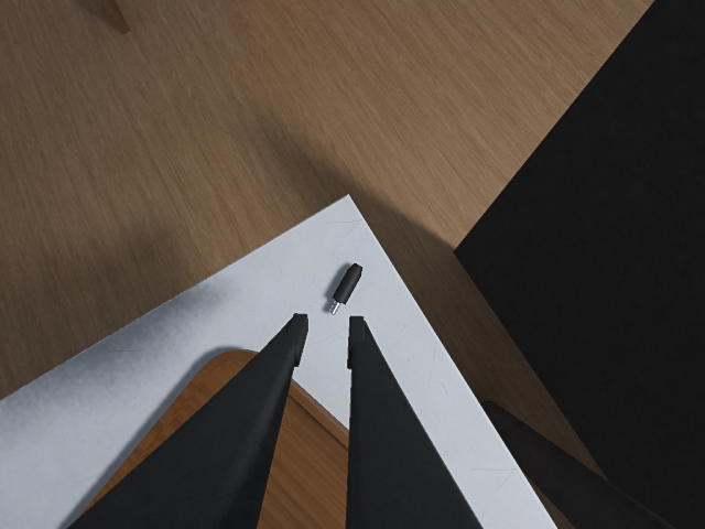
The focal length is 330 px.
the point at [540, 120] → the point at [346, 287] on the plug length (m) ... 1.354
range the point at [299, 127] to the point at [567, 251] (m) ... 1.127
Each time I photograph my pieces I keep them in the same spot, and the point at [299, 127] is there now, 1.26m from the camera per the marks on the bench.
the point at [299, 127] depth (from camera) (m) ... 1.26
